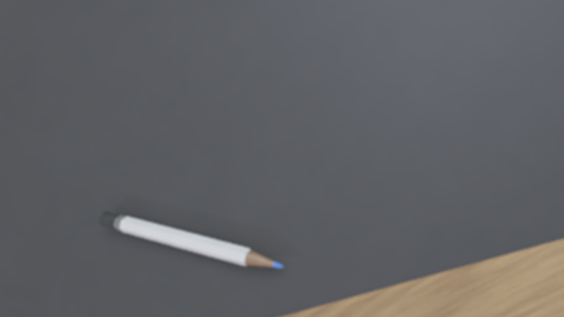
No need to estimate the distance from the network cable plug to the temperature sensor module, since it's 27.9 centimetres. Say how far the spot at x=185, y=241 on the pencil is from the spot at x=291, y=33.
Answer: 11.3 centimetres
